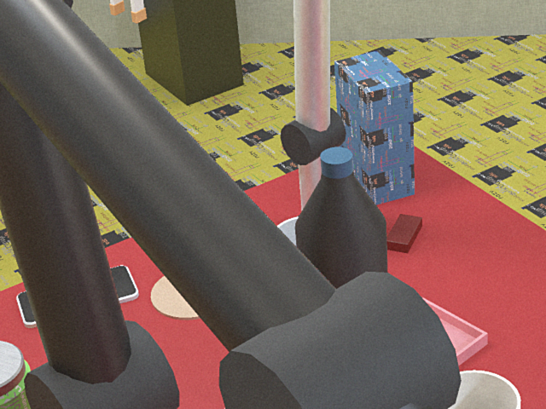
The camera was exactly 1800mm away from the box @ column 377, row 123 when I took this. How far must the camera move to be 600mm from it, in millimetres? Going by the figure you gave, it's 1200mm.
